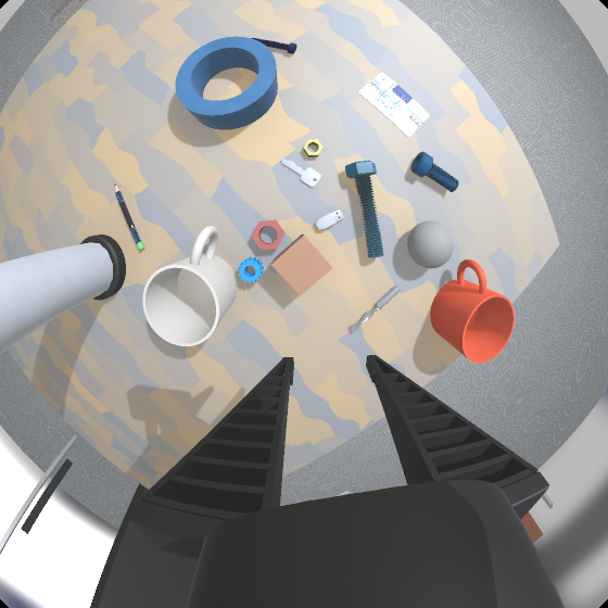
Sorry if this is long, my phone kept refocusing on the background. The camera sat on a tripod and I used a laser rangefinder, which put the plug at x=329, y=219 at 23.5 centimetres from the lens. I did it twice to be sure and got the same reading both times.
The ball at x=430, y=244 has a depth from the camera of 21.1 centimetres.
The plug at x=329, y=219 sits 23.5 centimetres from the camera.
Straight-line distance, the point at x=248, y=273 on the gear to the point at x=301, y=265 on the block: 5.9 centimetres.
